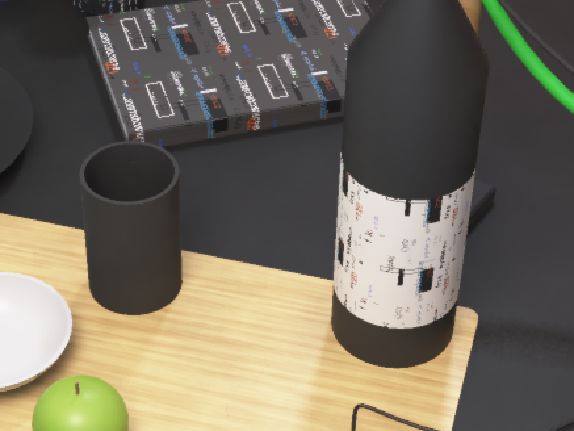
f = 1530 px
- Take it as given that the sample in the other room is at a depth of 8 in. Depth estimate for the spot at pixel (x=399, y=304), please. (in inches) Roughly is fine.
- 40 in
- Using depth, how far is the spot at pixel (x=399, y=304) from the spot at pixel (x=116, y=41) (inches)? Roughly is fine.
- 17 in
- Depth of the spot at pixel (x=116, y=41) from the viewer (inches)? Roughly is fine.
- 52 in
